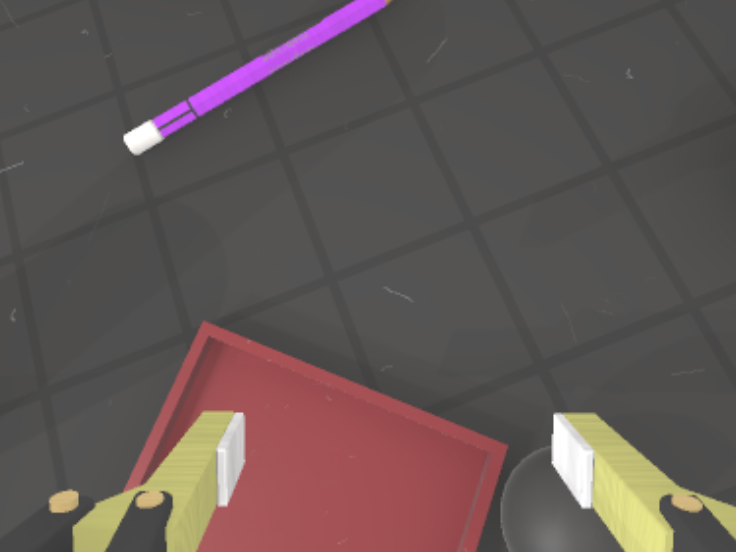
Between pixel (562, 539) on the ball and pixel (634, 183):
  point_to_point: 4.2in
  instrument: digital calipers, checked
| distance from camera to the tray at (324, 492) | 6.2in |
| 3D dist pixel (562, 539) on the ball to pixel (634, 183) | 4.2in |
